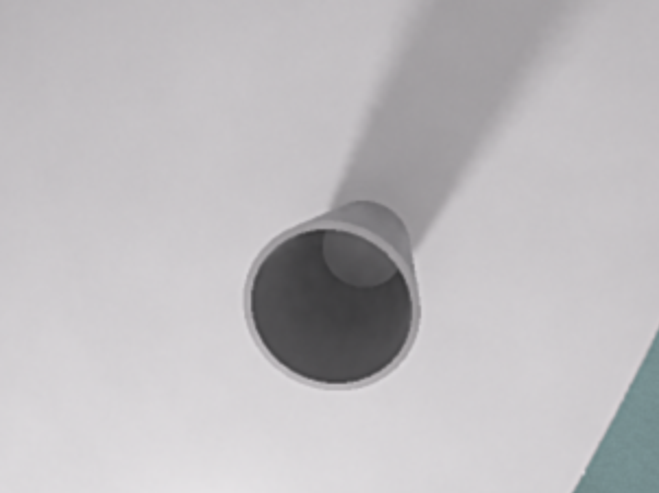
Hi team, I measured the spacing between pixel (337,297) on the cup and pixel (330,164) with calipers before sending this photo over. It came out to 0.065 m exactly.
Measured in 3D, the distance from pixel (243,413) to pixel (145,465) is 0.087 m.
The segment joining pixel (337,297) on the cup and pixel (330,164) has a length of 0.065 m.
